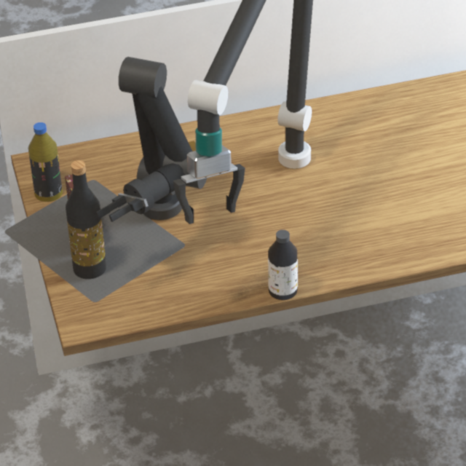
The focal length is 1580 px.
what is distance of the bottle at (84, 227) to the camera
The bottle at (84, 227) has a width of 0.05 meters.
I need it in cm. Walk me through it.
True size = 5.0 cm (your figure)
Edges: (67, 221), (97, 218)
Size in pixels = sqrt((97 - 67)^2 + (221 - 218)^2) = 30 px
Depth = focal length * true size / size in pixels = 1580 * 5.0 / 30 = 263.3 cm
